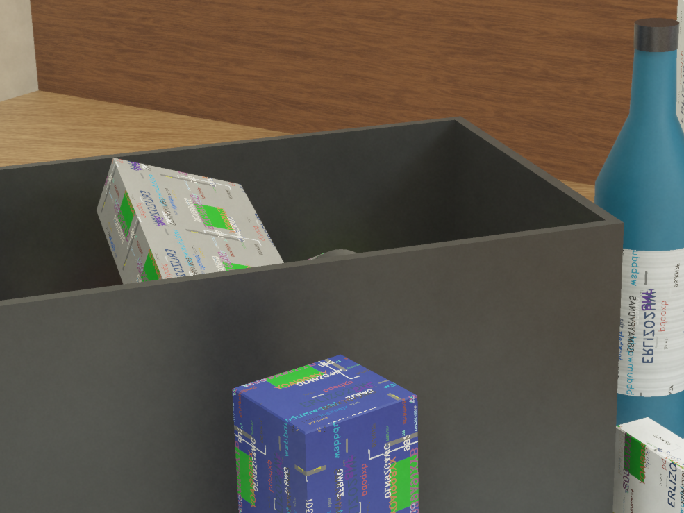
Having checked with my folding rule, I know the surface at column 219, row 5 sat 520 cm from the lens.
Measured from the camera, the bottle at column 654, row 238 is 118 cm away.
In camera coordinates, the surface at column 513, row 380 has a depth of 103 cm.
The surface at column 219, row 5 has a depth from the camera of 520 cm.
